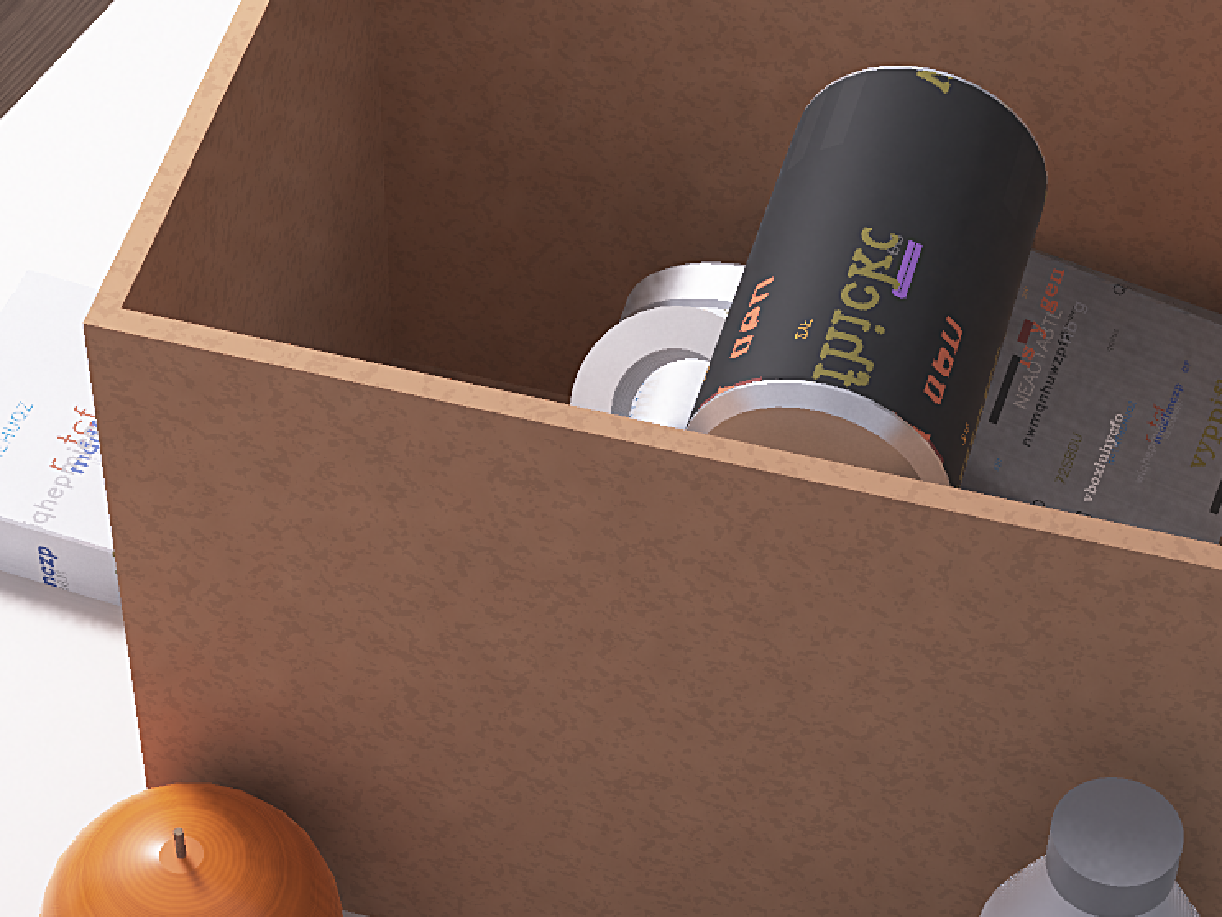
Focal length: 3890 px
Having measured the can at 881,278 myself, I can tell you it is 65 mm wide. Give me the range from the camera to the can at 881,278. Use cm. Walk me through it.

Real span = 6.5 cm (from the question)
Opposite edges: (757, 233), (1012, 310)
Apparent span = √((1012 − 757)² + (310 − 233)²) = 266 px
Distance = focal length × real span ÷ apparent span = 3890 × 6.5 ÷ 266 = 95.1 cm
